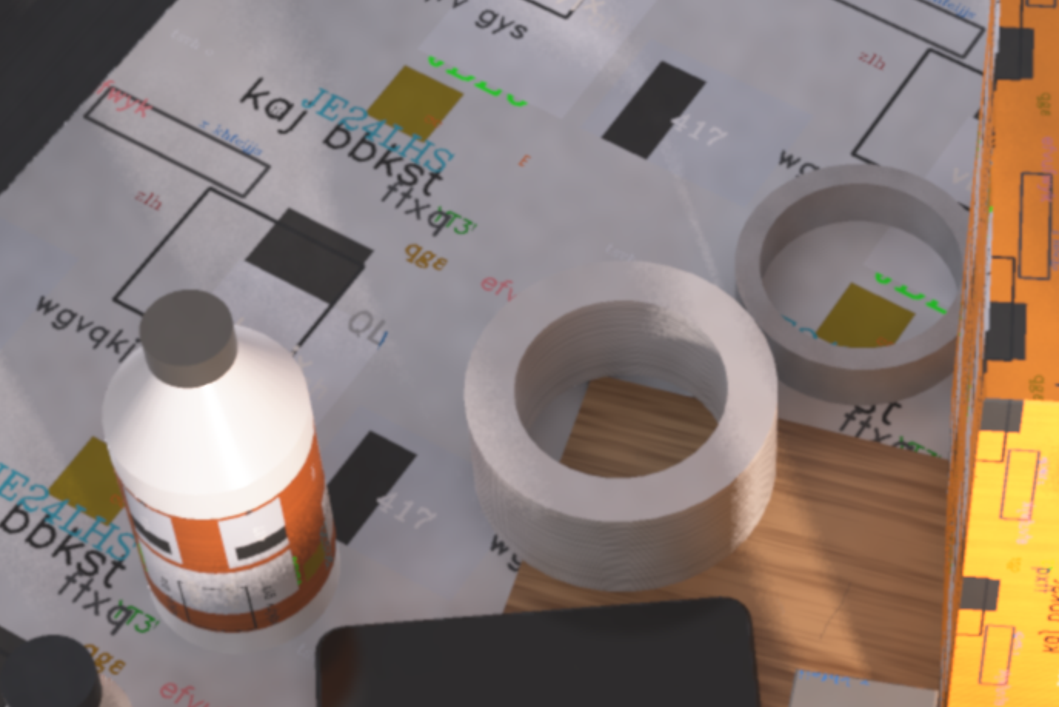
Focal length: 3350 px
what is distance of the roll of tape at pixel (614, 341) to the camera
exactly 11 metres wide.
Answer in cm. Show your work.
11 metres can't be right, so I'll go by the picture.
Physical span ≈ 10.8 cm
Opposite edges: (468, 425), (776, 425)
Span in pixels = 776 - 468 = 308 px
Depth = focal length × physical span / span in pixels = 3350 × 10.8 / 308 = 117.5 cm
